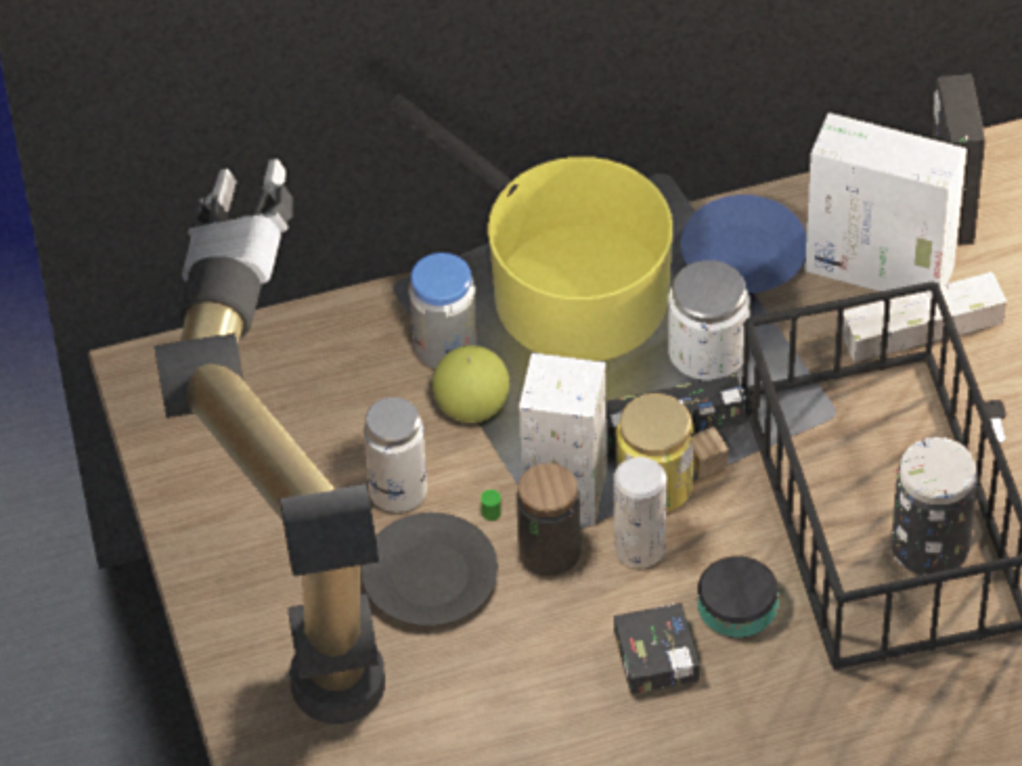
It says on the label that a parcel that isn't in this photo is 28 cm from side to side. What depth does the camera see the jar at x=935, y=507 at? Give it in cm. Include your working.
Real size: about 8.0 cm
Edges: (895, 502), (972, 511)
Size in pixels = sqrt((972 - 895)^2 + (511 - 502)^2) = 78 px
Focal length: about 4000 px
Depth = focal length * real size / size in pixels = 4000 * 8.0 / 78 = 410.3 cm
